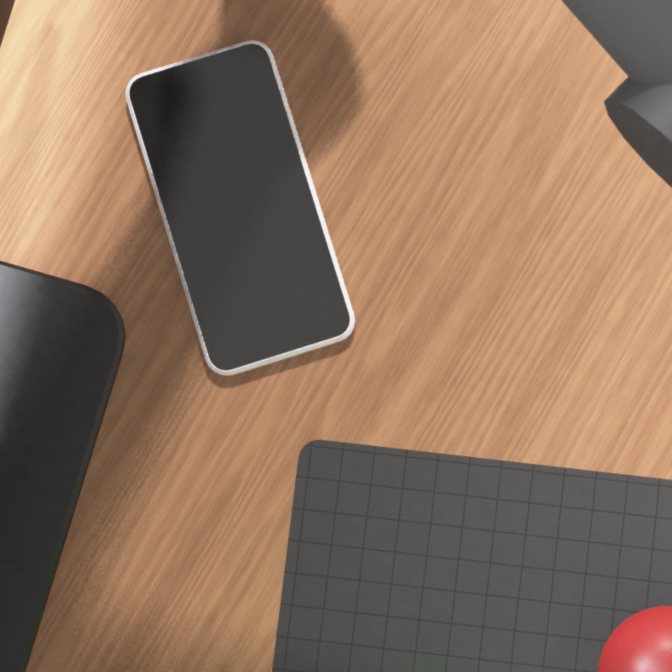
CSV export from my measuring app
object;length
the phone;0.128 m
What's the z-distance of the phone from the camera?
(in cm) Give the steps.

True span = 12.8 cm (as stated)
Endpoints: (192, 57), (286, 357)
Apparent span = √((286 - 192)² + (357 - 57)²) = 314 px
Focal length ≈ 2090 px
Distance = focal length · true span / apparent span = 2090 · 12.8 / 314 = 85.2 cm
